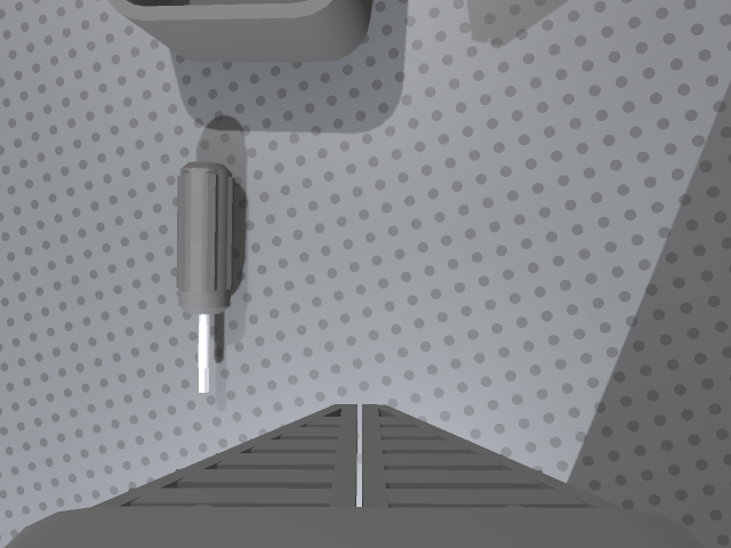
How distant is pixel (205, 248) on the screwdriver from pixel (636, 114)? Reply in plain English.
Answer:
Going straight from pixel (205, 248) on the screwdriver to pixel (636, 114) covers 6.7 in.
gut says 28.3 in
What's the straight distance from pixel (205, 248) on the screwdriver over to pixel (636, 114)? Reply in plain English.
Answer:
In the real scene, pixel (205, 248) on the screwdriver and pixel (636, 114) are separated by 6.7 in, point to point.
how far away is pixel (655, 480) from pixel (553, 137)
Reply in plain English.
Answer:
Taking depth into account, pixel (553, 137) and pixel (655, 480) are 5.3 in apart.
